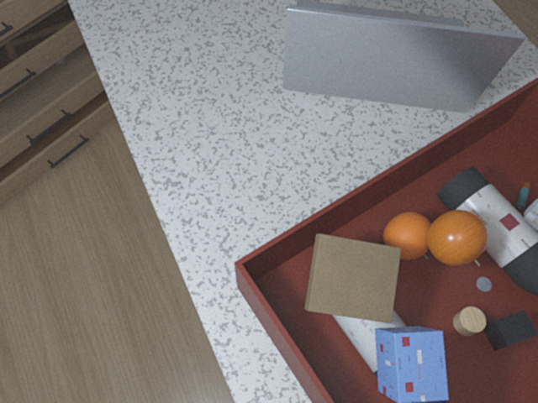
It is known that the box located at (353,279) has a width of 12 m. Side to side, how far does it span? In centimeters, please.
Roughly 11.9 cm. The 12 m figure must have the wrong number or unit.
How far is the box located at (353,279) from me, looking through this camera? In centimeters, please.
63.8 cm.
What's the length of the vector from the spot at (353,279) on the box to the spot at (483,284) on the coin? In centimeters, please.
26.3 cm.
